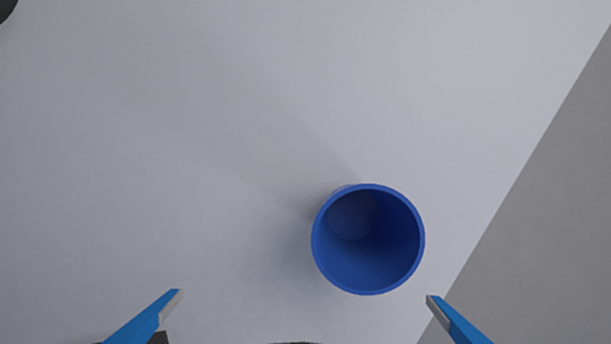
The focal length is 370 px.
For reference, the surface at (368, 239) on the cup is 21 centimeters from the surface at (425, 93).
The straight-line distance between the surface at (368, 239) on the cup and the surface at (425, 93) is 21 centimeters.
